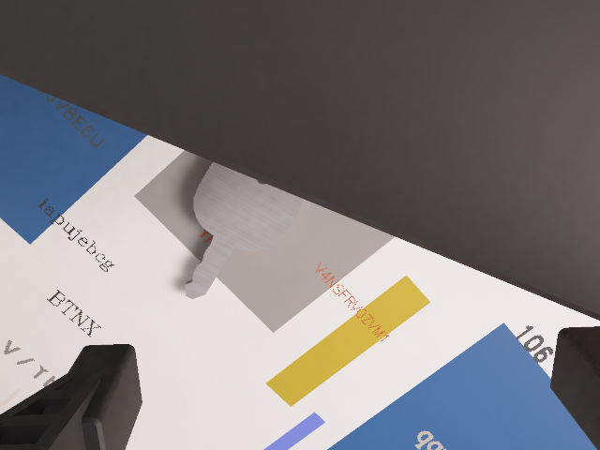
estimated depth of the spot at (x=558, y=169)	5.1 centimeters
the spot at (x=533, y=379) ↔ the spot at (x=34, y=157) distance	15.5 centimeters
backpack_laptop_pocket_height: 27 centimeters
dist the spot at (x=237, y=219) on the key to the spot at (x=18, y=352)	7.6 centimeters
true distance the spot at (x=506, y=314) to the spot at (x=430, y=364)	2.7 centimeters
